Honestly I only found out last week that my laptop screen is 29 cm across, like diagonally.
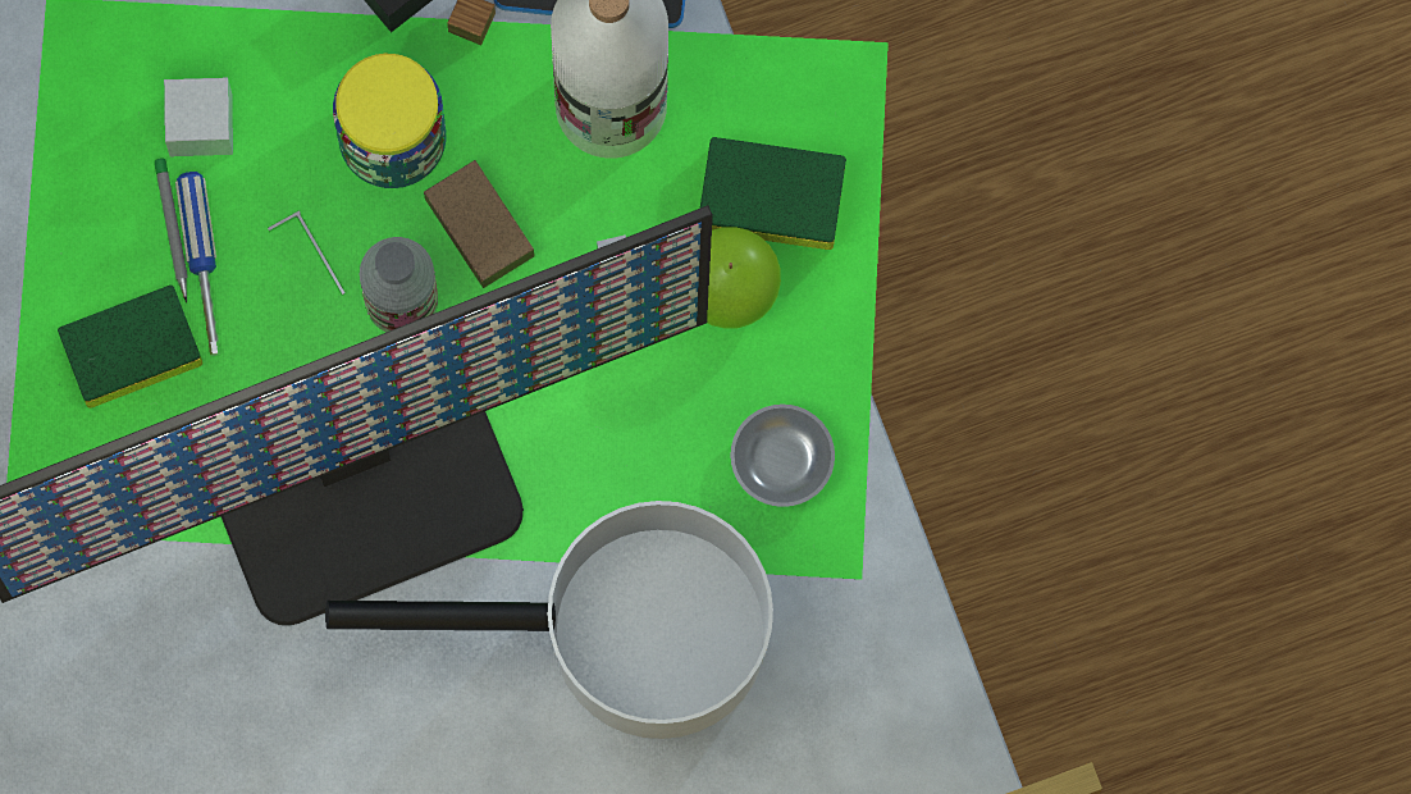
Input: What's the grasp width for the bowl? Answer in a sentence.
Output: Measured across, the bowl comes to 8 cm.
